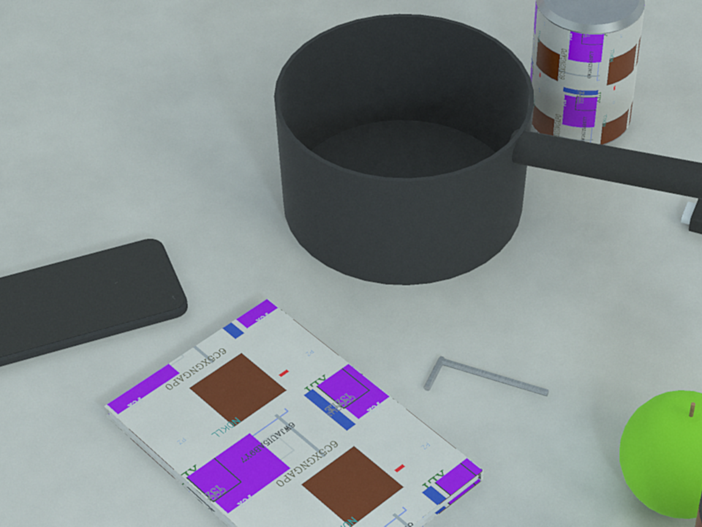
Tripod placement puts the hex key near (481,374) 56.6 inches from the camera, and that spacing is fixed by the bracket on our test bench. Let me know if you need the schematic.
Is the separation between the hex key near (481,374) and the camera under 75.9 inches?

Yes.

